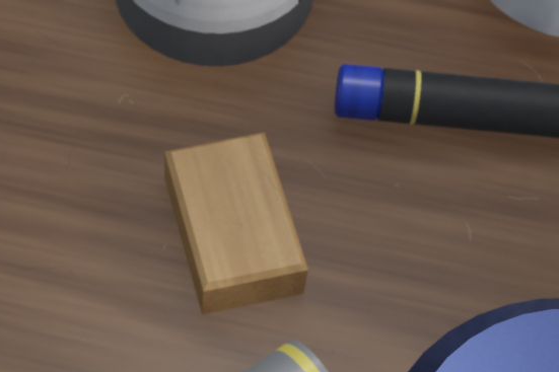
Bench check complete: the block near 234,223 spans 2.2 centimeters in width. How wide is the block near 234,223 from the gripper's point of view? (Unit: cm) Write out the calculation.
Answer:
Physical size = 2.2 cm (from the question)
So the width is 2.2 cm.
